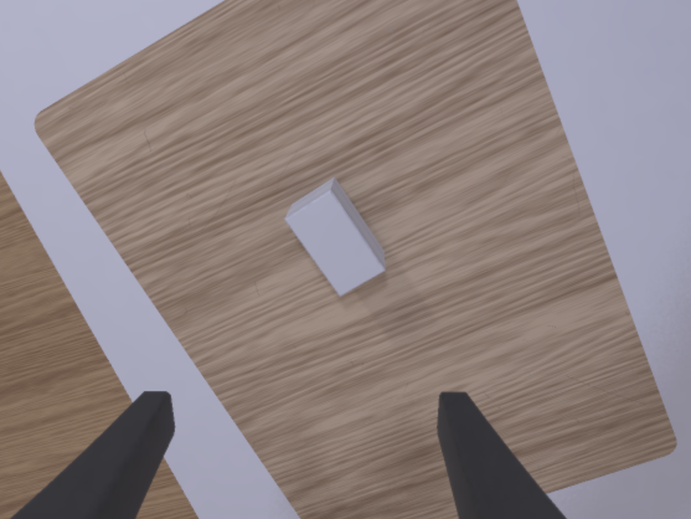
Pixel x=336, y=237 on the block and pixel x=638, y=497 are 29.6 cm apart.
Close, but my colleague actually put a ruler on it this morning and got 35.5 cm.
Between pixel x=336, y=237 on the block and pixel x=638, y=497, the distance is 35.5 cm.
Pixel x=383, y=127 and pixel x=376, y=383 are 20.3 cm apart.
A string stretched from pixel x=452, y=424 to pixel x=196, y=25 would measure 29.5 cm.
